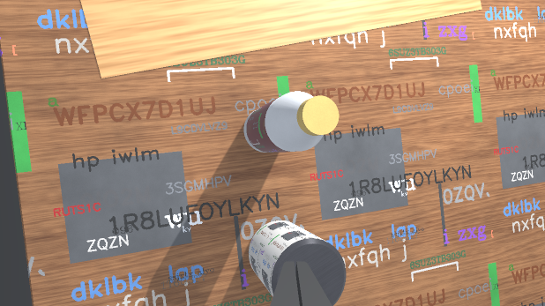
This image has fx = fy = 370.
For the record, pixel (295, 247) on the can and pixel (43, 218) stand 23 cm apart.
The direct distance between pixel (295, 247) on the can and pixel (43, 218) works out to 23 cm.
